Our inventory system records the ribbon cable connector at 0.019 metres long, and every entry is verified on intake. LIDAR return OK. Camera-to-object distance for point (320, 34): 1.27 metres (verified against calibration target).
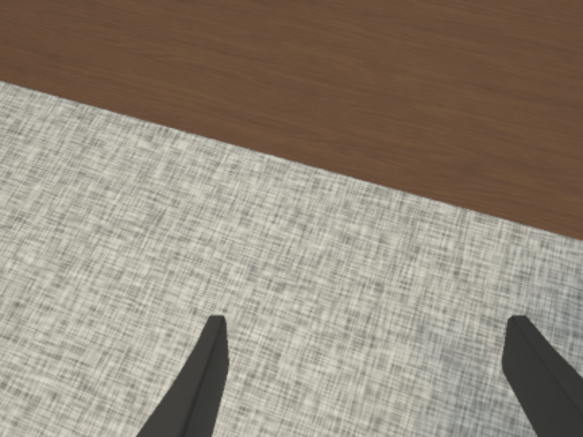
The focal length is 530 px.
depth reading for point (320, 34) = 1.27 metres
